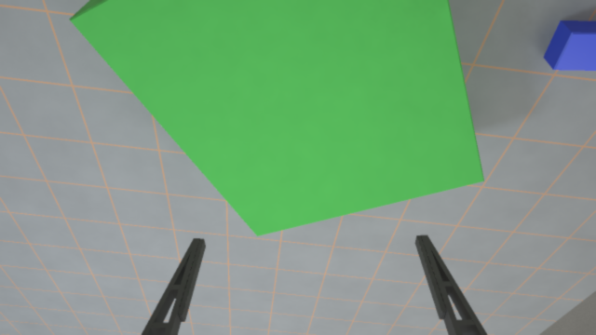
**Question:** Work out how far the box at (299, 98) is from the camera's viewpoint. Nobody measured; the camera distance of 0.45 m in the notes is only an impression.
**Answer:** The box at (299, 98) has a depth from the camera of 0.226 m.

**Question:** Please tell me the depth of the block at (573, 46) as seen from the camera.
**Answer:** In camera coordinates, the block at (573, 46) has a depth of 0.233 m.

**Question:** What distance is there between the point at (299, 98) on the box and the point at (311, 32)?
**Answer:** The point at (299, 98) on the box and the point at (311, 32) are 0.04 m apart.

